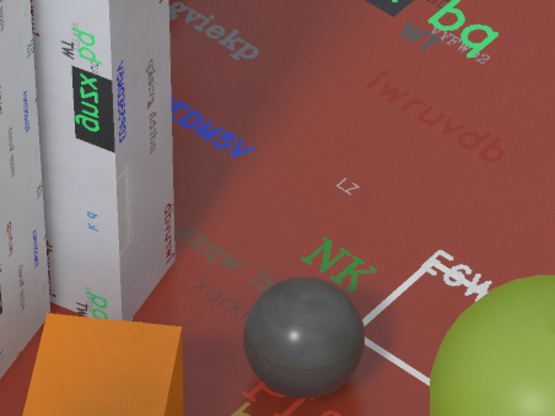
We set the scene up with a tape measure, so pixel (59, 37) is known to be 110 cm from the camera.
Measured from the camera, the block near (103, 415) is 110.7 cm away.
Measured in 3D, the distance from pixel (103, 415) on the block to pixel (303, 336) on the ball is 8.3 cm.
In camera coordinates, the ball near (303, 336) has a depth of 114.4 cm.
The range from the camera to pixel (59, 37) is 110 cm.
